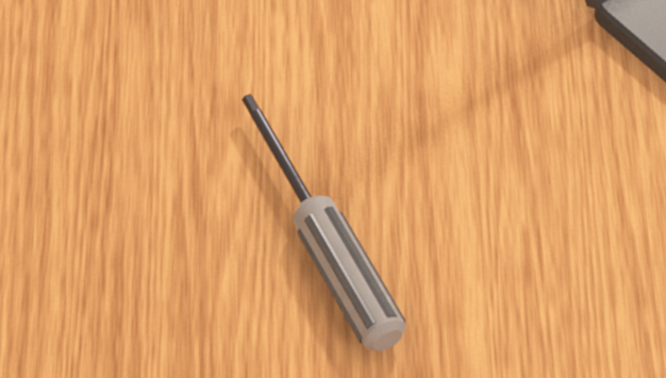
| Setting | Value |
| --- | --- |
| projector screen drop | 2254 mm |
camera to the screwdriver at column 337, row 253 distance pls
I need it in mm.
I'd say 1077 mm.
